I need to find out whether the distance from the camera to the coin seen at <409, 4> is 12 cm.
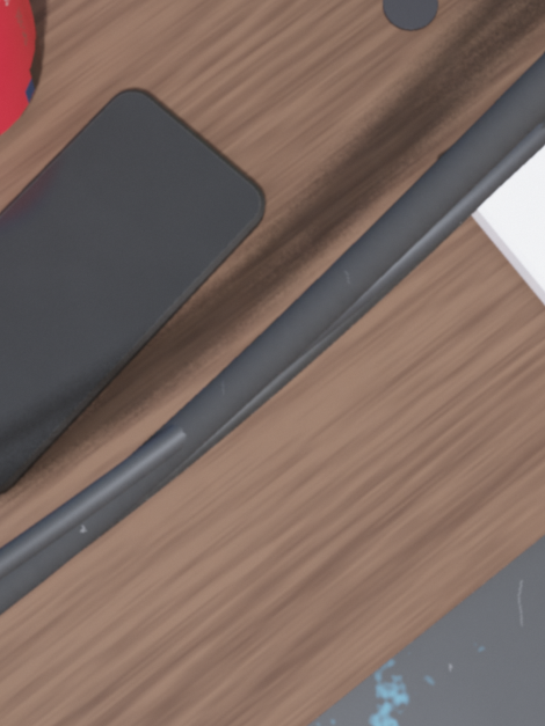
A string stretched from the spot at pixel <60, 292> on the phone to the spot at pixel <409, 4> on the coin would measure 16.7 cm.
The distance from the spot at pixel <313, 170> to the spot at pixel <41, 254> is 10.2 cm.
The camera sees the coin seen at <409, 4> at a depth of 75.4 cm.
